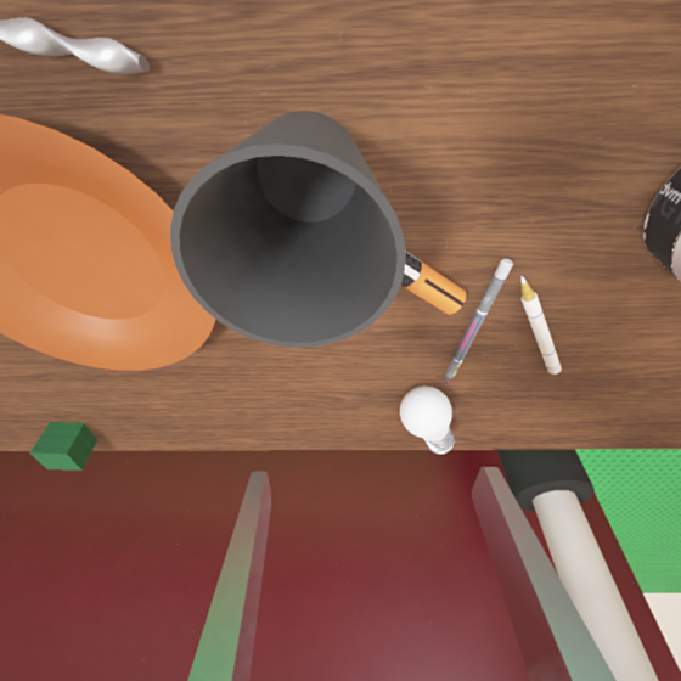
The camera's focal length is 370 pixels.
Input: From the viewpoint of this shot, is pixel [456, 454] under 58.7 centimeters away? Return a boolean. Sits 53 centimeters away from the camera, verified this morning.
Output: True
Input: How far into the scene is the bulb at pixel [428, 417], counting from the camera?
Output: That's 24.4 centimeters.
